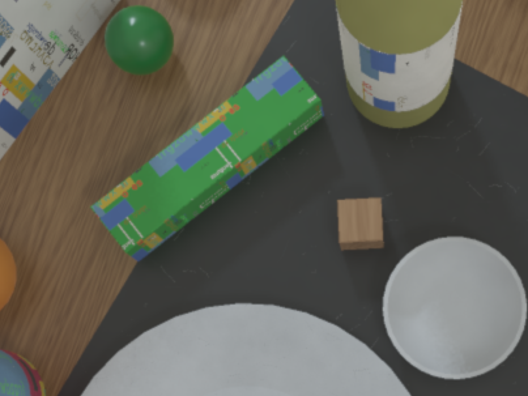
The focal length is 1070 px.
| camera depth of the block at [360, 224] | 74 centimeters |
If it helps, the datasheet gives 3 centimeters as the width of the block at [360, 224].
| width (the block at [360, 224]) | 3 centimeters |
